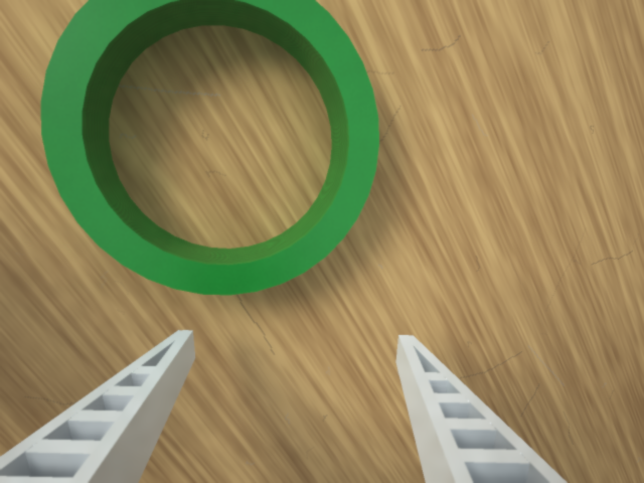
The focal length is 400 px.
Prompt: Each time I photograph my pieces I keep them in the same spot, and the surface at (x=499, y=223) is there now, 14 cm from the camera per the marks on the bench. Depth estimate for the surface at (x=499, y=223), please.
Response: 14 cm

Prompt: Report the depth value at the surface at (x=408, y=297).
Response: 13.8 cm

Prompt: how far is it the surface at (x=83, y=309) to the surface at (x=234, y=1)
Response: 9.4 cm

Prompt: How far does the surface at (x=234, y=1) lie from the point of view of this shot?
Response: 9.2 cm

